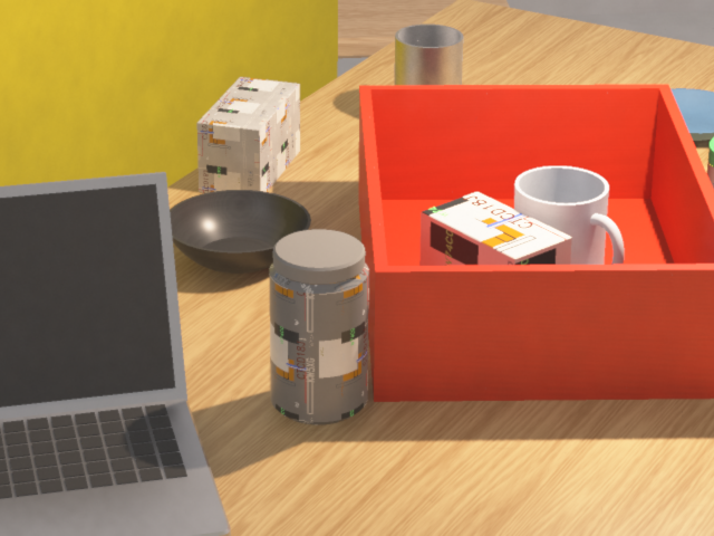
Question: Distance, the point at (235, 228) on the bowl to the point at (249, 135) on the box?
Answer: 0.11 m

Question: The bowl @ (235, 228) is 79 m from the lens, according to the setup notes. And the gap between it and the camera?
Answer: It looks closer to 2.06 m, so I'd double-check that 79 m.

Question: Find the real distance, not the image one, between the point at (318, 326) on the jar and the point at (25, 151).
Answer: 0.65 m

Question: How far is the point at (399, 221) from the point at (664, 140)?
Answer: 0.26 m

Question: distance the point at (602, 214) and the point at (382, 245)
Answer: 0.25 m

